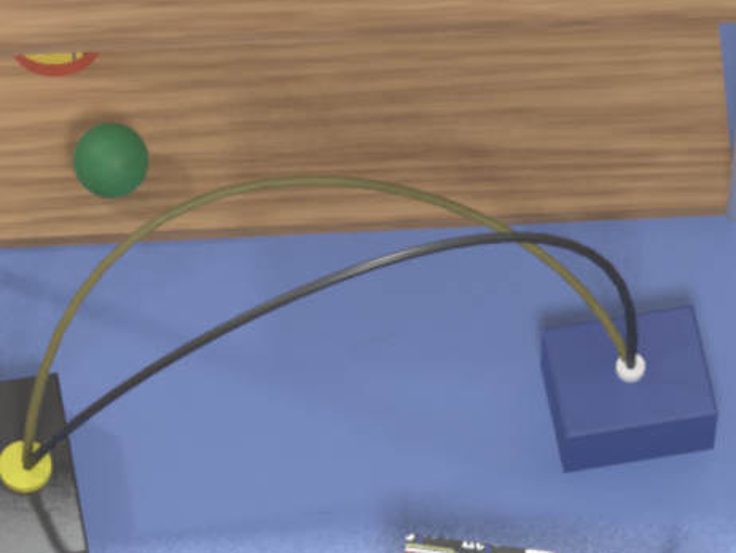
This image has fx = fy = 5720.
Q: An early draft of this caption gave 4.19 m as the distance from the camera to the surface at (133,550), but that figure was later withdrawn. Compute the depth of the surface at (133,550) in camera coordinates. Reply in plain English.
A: Measured from the camera, the surface at (133,550) is 3.13 m away.
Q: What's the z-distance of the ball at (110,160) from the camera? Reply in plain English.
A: In camera coordinates, the ball at (110,160) has a depth of 3.18 m.
